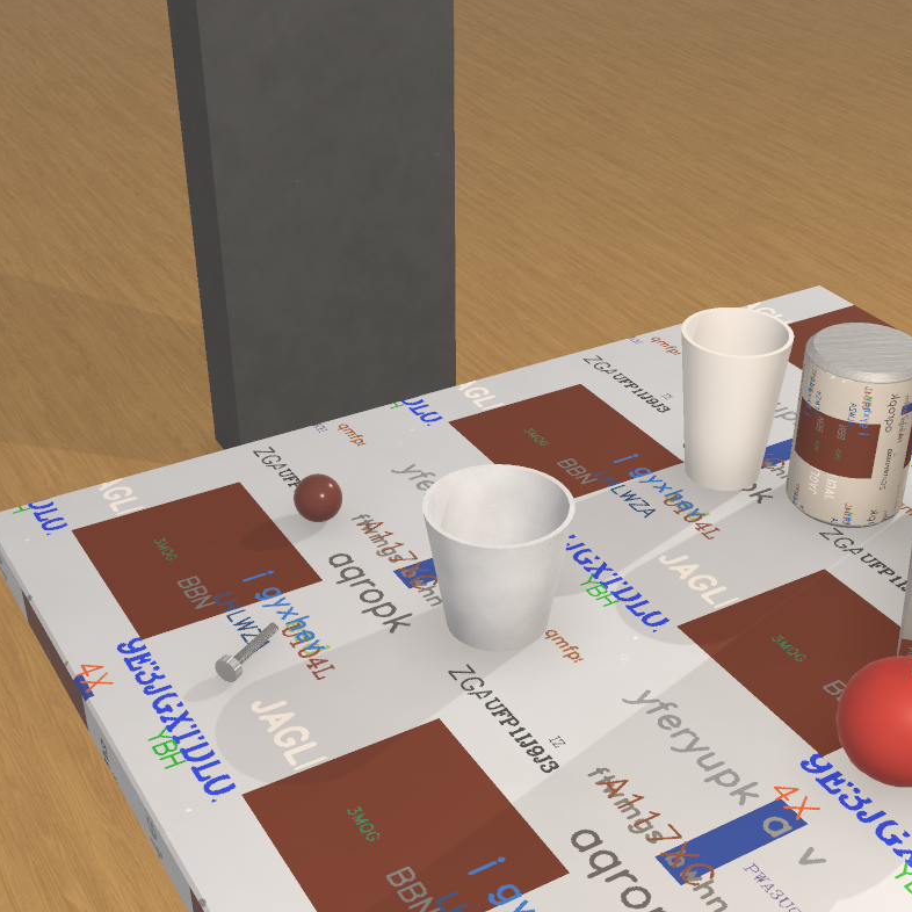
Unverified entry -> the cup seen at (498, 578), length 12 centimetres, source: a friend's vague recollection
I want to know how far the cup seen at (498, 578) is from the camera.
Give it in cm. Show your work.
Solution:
Actual size: about 10.4 cm
Edges: (465, 644), (508, 465)
Apparent size = sqrt((508 - 465)^2 + (644 - 465)^2) = 184 px
Focal length: about 1490 px
Distance = focal length * actual size / apparent size = 1490 * 10.4 / 184 = 84.2 cm
